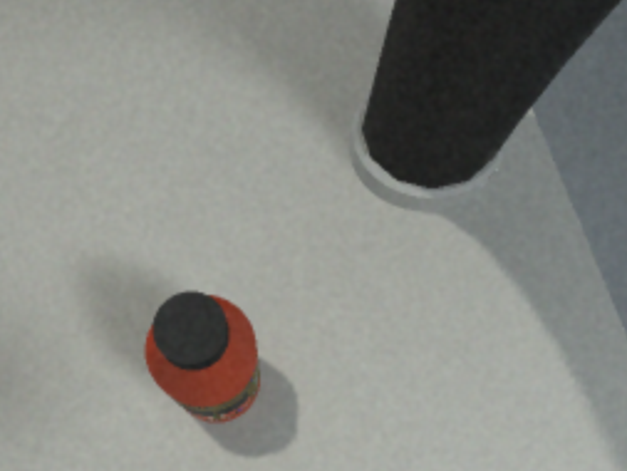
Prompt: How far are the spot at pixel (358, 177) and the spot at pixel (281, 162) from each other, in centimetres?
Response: 4.9 centimeters

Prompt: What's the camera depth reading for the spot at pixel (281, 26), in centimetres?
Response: 43 centimeters

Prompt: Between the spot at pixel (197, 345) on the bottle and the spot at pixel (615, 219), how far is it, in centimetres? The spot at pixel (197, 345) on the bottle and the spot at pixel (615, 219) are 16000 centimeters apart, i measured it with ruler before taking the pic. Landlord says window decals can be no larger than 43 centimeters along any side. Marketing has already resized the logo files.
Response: Roughly 101.2 centimeters. The 16000 centimeters figure must have the wrong number or unit.

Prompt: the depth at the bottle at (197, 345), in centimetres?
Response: 21.8 centimeters

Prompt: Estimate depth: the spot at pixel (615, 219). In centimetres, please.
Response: 108 centimeters

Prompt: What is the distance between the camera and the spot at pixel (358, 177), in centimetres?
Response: 38.5 centimeters

